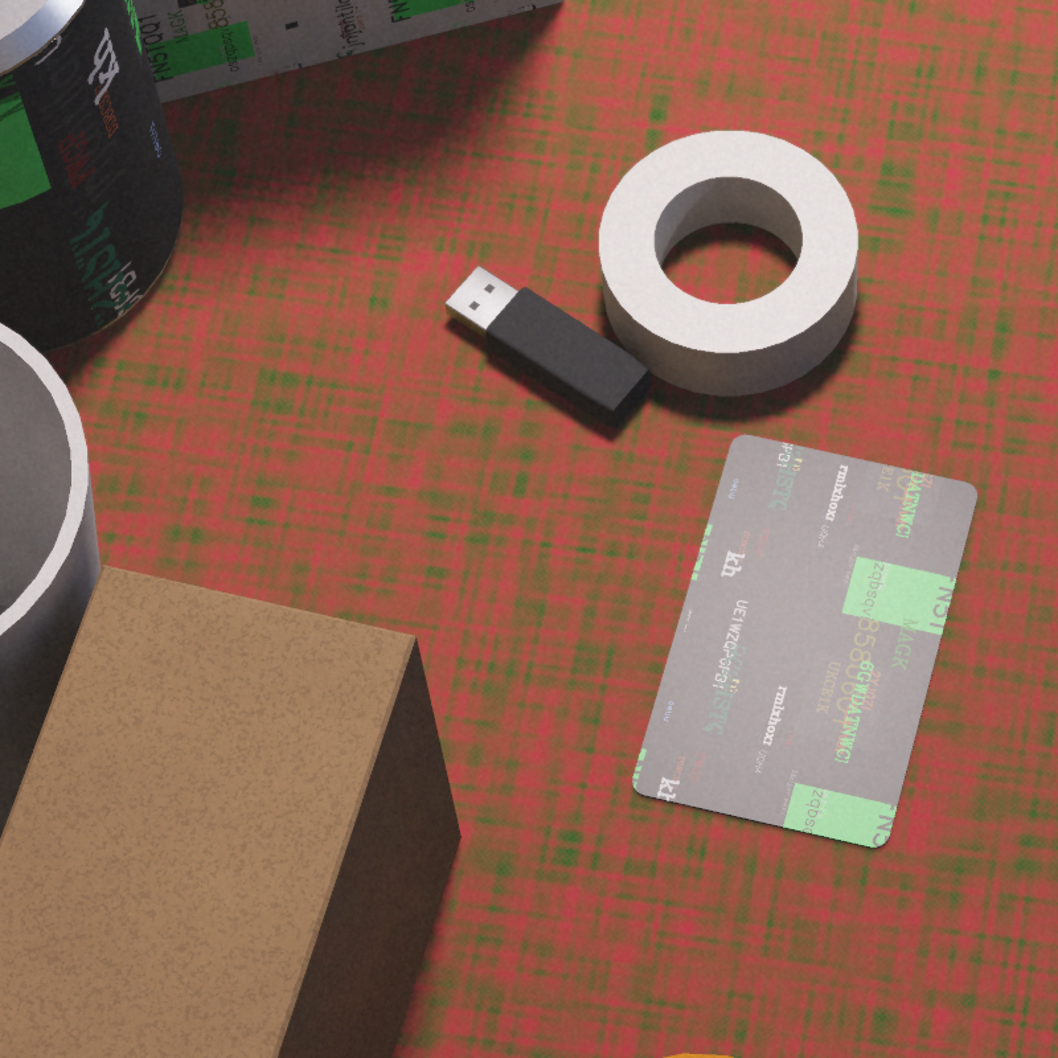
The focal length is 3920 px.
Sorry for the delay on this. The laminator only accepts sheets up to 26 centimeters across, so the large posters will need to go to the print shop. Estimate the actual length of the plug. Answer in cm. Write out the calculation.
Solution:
Distance from the camera ≈ 84.2 cm
Edge pixels: (460, 287), (637, 402)
Span in the image = √((637 - 460)² + (402 - 287)²) = 211 px
Real span = distance from the camera · span in the image / focal length = 84.2 · 211 / 3920 = 4.5 cm
